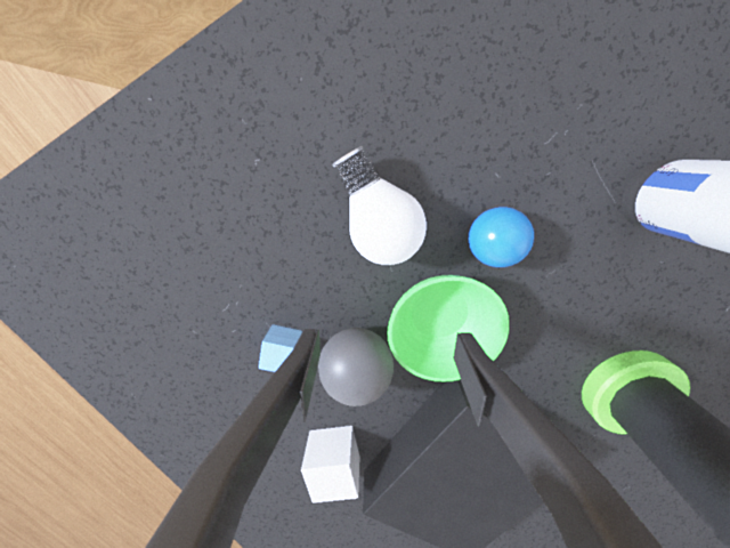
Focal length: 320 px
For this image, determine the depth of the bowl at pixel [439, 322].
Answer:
29.9 cm
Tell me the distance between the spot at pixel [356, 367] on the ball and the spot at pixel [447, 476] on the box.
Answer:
16.1 cm
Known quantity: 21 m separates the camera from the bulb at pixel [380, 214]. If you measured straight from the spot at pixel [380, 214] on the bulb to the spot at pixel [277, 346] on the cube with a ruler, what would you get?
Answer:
15.3 cm
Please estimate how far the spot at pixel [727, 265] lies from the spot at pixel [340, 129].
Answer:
35.4 cm
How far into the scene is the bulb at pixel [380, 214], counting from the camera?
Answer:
Roughly 21.4 cm. The 21 m figure must have the wrong number or unit.
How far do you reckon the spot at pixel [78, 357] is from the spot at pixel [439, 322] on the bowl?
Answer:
37 cm
